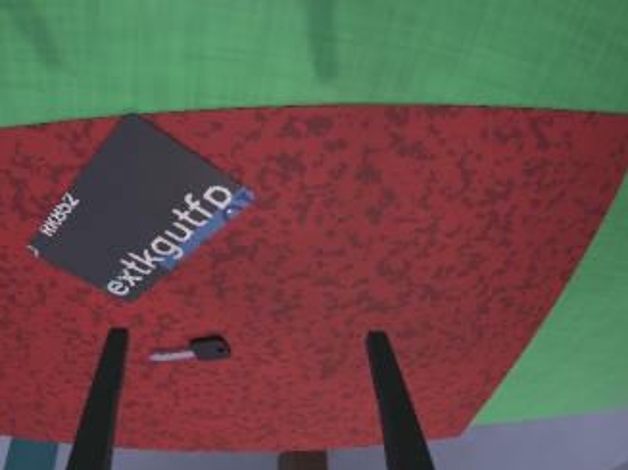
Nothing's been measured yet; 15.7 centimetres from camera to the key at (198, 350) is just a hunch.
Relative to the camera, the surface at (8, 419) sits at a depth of 30.5 centimetres.
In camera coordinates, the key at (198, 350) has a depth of 23.4 centimetres.
